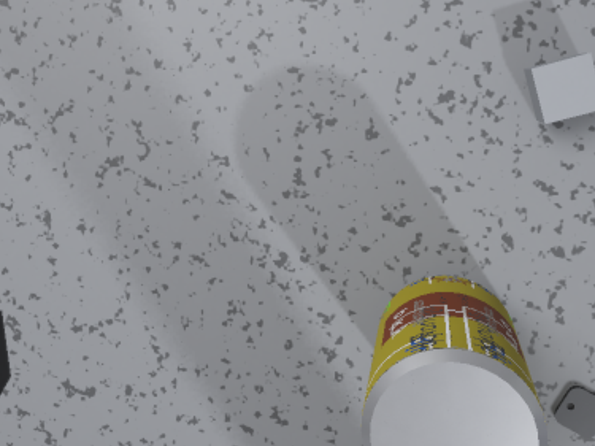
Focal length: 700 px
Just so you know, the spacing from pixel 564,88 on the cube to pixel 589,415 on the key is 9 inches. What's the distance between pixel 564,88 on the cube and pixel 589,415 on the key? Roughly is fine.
Using the given value, 9 inches.
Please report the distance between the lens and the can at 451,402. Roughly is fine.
The depth is 14 inches.
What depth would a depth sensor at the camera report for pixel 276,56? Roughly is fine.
19 inches.
